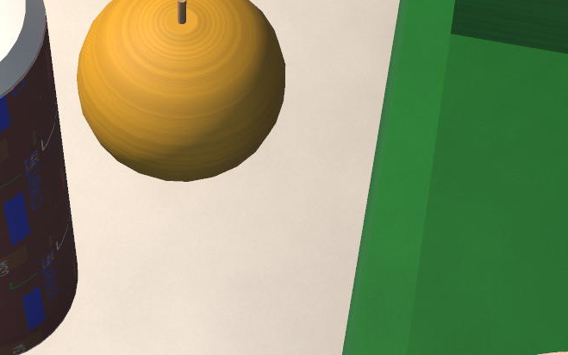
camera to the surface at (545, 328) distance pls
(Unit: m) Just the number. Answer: 0.428
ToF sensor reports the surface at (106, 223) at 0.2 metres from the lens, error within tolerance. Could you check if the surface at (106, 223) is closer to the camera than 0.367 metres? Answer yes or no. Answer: Yes
